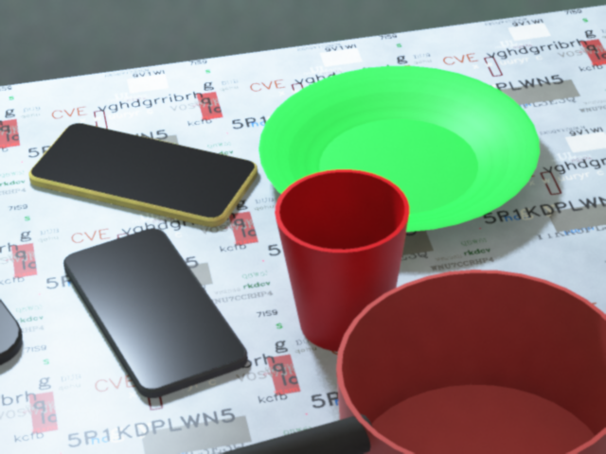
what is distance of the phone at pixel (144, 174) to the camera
Around 138.4 centimeters
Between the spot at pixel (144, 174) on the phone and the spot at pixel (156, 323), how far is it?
Around 16.5 centimeters
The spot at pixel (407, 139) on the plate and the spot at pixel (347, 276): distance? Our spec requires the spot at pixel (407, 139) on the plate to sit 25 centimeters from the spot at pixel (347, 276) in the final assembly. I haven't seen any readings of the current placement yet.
Around 25.3 centimeters
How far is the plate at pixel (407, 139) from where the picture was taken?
Around 141.4 centimeters
